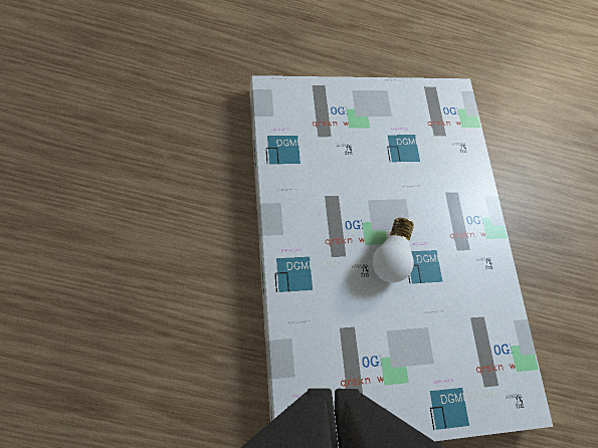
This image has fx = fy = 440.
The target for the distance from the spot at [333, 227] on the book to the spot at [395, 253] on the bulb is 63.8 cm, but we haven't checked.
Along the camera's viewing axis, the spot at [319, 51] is 31.9 cm out.
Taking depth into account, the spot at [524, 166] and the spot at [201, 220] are 22.9 cm apart.
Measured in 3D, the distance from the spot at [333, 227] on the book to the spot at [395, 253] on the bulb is 4.2 cm.
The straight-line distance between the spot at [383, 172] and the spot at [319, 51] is 10.9 cm.
